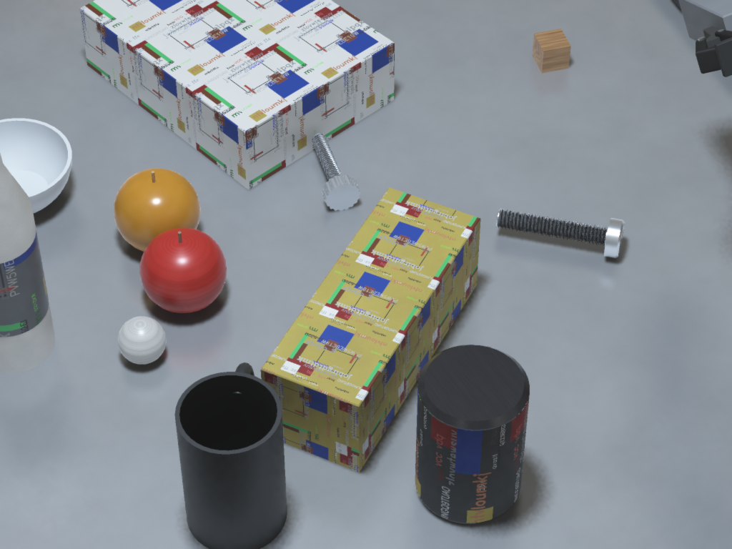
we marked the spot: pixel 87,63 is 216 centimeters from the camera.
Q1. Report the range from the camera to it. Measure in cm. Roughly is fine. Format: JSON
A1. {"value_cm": 216}

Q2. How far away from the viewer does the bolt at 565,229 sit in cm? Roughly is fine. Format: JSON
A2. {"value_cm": 194}

